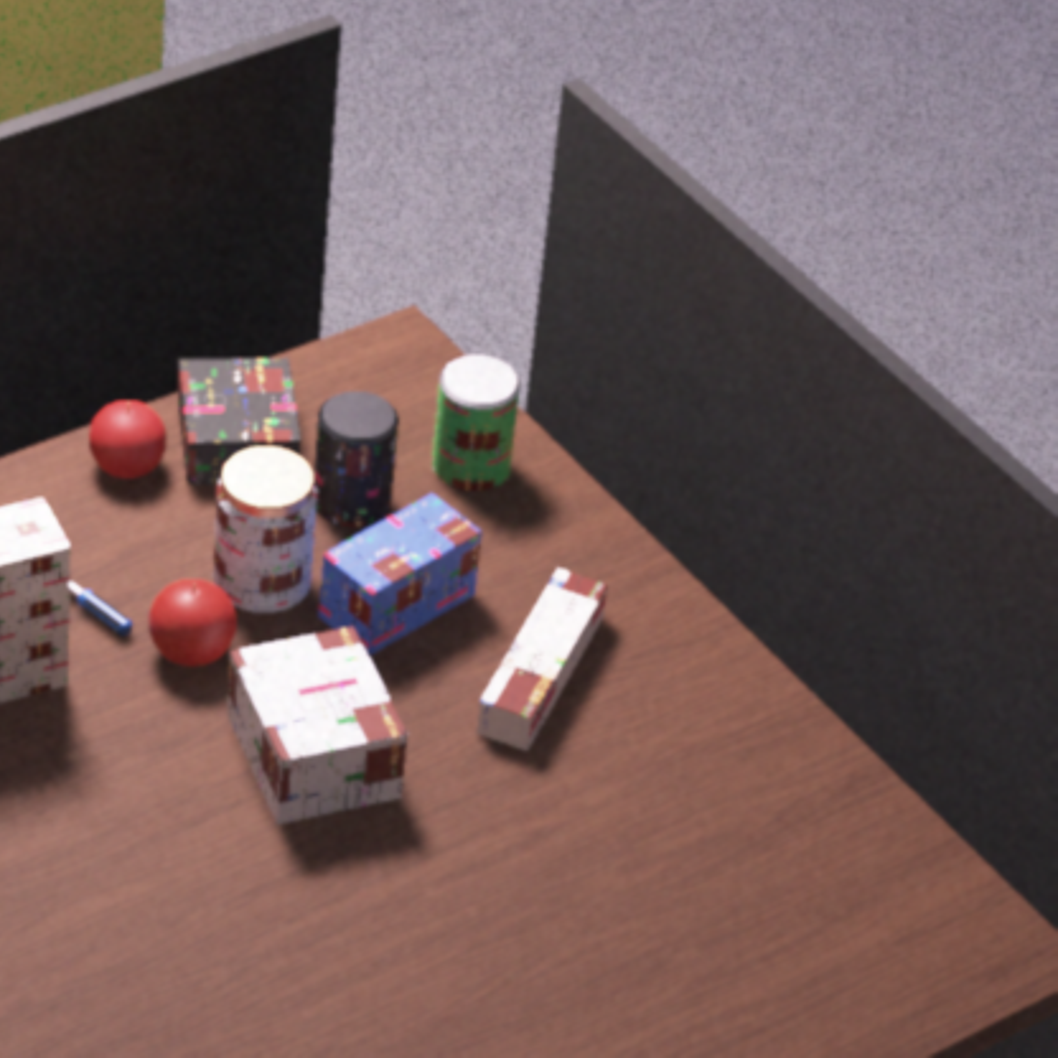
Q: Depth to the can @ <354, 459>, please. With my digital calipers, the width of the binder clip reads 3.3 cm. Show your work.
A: Physical size ≈ 6.9 cm
Edges: (317, 456), (393, 463)
Apparent size = √((393 - 317)² + (463 - 456)²) = 76 px
Focal length ≈ 3900 px
Distance = focal length × physical size / apparent size = 3900 × 6.9 / 76 = 354.1 cm
